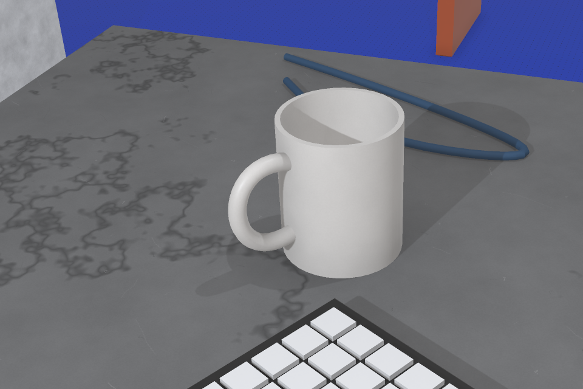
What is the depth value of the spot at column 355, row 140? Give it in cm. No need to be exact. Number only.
54
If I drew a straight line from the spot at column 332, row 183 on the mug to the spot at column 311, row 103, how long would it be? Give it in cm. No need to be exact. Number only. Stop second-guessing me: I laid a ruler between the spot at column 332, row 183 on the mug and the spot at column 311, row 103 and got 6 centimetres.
6
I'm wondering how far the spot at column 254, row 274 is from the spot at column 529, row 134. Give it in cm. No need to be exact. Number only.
22
